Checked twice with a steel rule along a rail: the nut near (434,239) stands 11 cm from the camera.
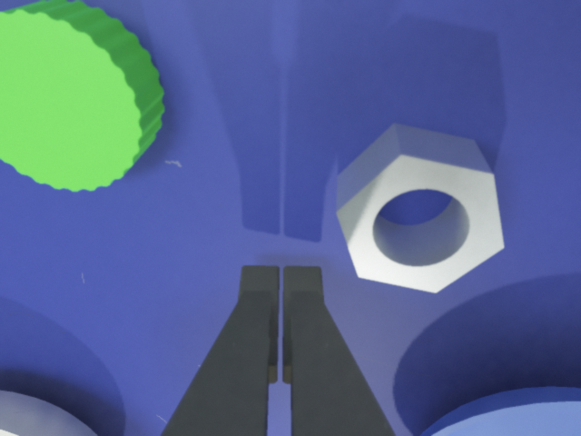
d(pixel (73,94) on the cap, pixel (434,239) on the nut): 9 cm.
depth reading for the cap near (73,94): 9 cm.
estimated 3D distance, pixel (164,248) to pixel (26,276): 5 cm.
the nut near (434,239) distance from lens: 11 cm.
